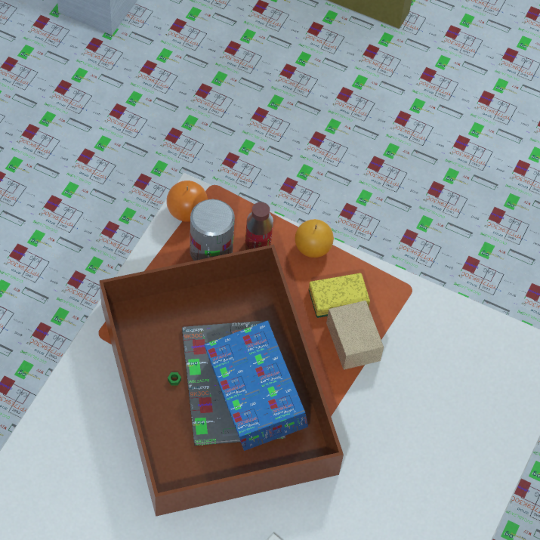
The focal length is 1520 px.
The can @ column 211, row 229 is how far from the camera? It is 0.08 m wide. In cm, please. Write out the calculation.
Physical size: about 8.0 cm (given)
Edge pixels: (191, 229), (234, 230)
Size in the image = sqrt((234 - 191)^2 + (230 - 229)^2) = 43 px
Depth = focal length * physical size / size in the image = 1520 * 8.0 / 43 = 282.8 cm
